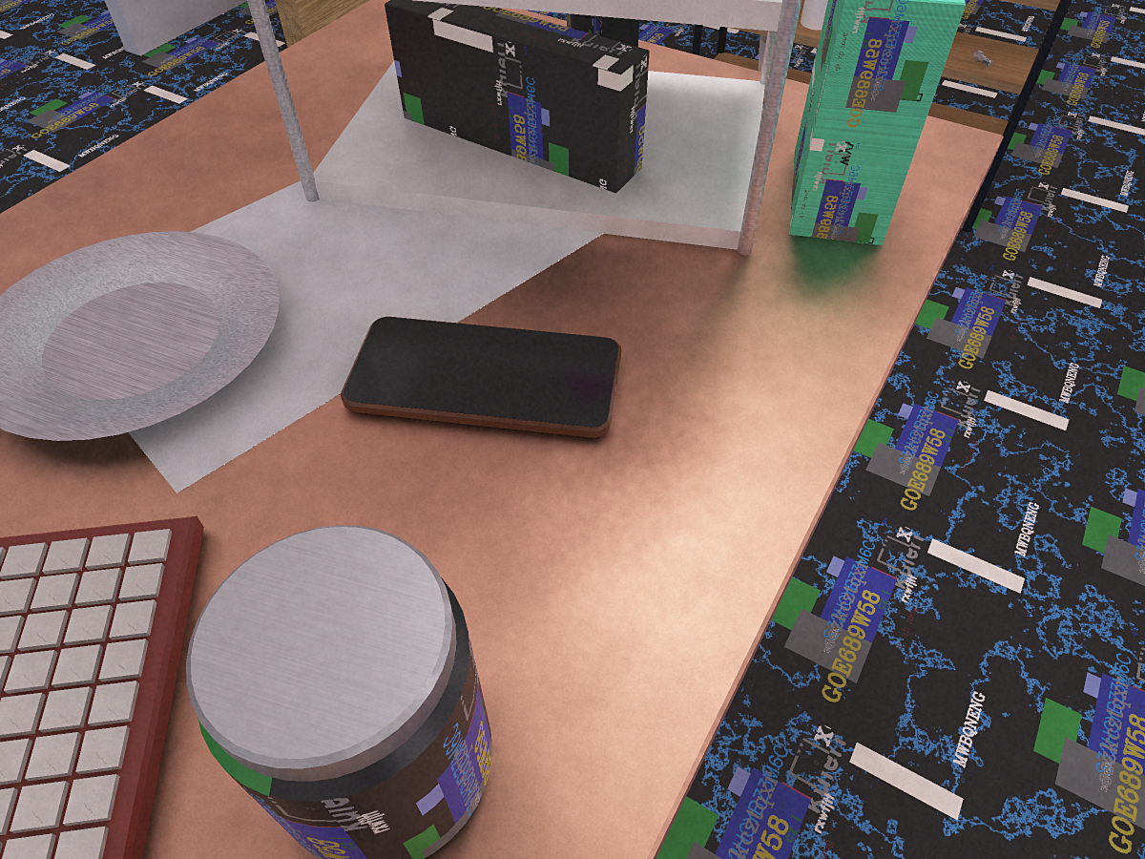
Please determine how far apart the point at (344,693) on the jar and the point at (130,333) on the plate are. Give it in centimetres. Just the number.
35.6
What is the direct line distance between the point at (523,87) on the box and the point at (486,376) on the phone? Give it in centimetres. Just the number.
21.7
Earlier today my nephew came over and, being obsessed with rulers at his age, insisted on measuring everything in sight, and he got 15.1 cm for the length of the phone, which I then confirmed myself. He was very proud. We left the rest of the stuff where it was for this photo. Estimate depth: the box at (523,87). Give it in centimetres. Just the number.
54.9
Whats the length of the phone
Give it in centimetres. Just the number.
15.1
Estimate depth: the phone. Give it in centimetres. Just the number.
46.5
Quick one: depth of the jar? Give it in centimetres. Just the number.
23.6
